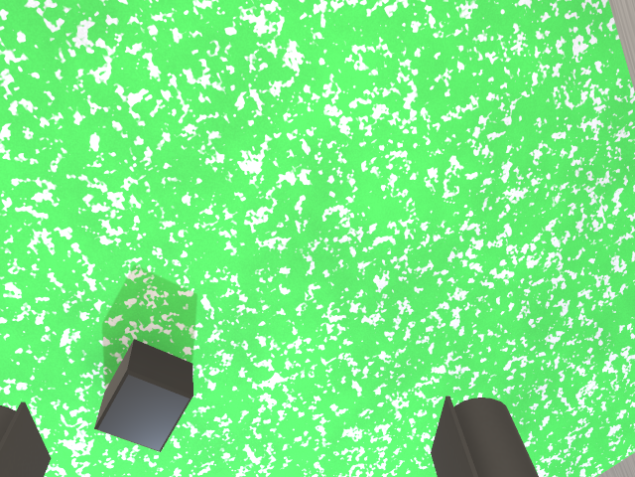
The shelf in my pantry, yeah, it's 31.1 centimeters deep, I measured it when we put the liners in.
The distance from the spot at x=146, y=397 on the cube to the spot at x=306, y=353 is 7.8 centimeters.
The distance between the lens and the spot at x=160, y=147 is 19.8 centimeters.
